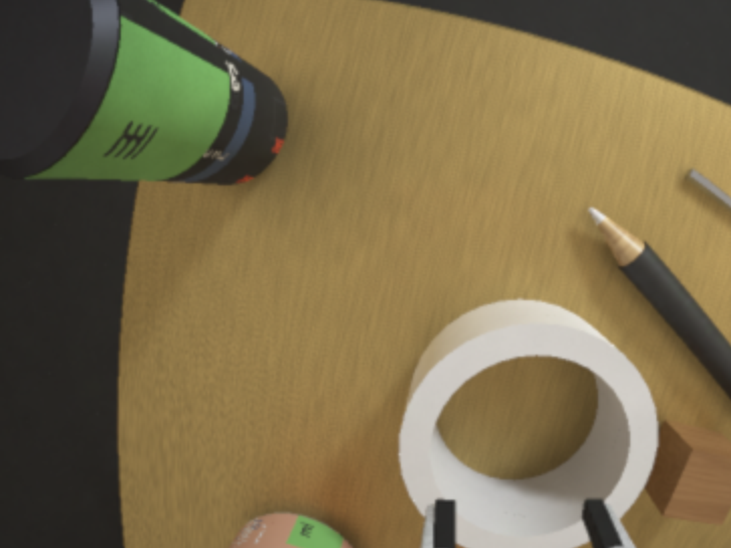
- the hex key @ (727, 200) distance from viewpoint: 19.5 centimeters.
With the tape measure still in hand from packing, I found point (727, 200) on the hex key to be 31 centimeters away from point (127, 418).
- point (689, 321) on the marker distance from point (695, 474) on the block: 6.7 centimeters.
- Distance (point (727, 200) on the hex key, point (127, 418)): 31 centimeters.
